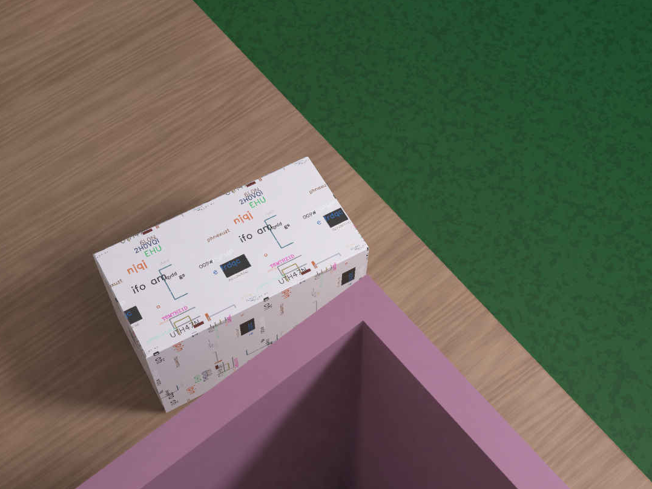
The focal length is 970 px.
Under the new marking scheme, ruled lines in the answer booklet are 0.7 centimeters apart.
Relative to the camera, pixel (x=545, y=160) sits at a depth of 143.1 centimeters.
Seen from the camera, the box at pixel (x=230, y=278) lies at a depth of 47.6 centimeters.
